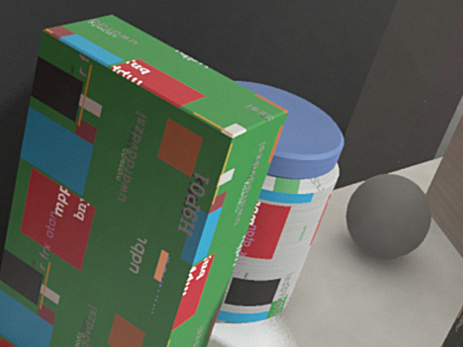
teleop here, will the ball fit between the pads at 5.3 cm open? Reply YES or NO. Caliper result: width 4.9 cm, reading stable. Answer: YES
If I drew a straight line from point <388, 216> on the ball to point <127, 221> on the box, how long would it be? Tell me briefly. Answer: I get 22.6 cm.
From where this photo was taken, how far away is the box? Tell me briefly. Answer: The depth is 31.6 cm.
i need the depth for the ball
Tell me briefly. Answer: The camera is 50.9 cm from the ball.
